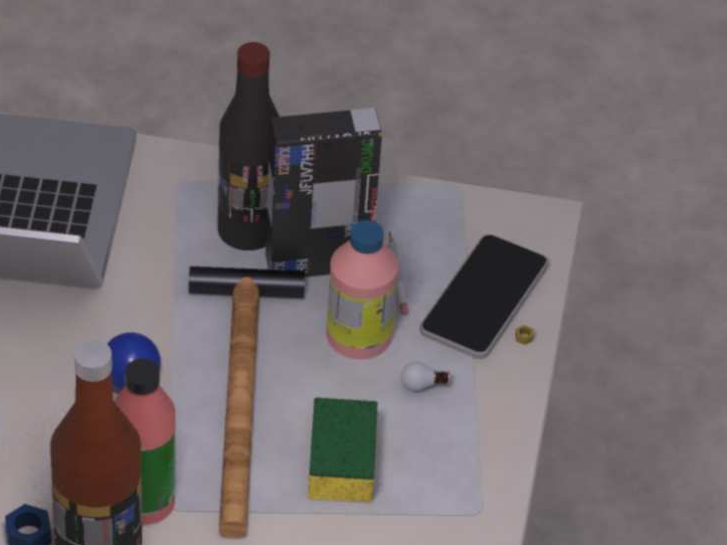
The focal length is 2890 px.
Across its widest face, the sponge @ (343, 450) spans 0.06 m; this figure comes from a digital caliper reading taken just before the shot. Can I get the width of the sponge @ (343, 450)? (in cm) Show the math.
Physical span ~ 6.0 cm (your figure)
No estimate is needed, so the answer is 6.0 cm.
